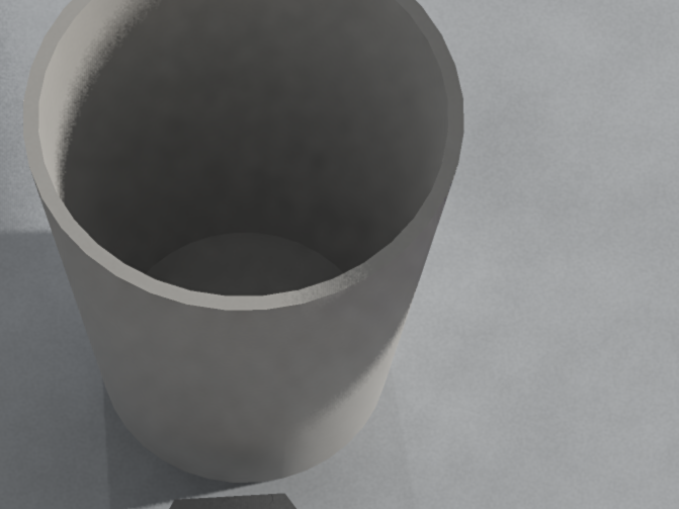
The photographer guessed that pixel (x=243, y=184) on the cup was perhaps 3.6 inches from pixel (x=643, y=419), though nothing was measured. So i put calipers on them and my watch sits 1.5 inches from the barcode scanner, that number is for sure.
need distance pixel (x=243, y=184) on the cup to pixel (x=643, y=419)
3.8 inches
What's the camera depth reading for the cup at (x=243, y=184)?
45.8 inches
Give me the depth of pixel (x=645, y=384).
45.9 inches
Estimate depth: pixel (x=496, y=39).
47.5 inches
